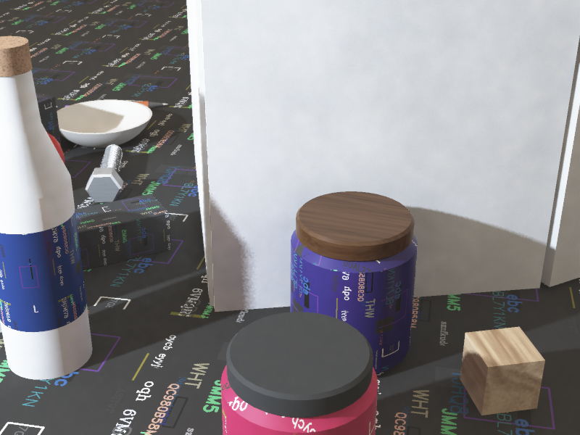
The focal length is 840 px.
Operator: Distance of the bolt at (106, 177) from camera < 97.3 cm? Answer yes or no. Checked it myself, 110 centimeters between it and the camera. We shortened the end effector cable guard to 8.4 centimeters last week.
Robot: No.
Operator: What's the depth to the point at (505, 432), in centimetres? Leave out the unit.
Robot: 72
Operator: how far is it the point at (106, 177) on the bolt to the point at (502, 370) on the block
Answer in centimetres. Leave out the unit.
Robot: 59.5
